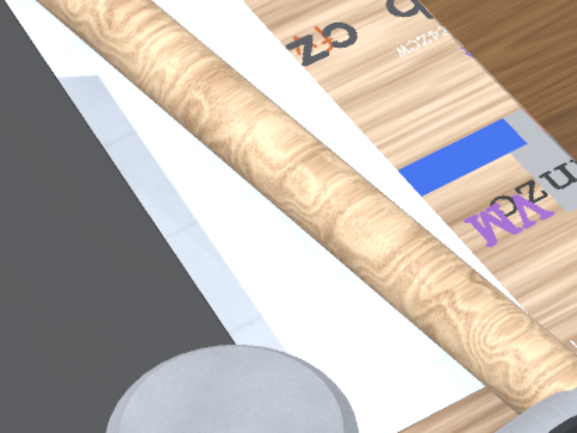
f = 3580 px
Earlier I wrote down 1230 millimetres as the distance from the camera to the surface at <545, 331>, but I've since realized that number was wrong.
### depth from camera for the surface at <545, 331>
1075 millimetres

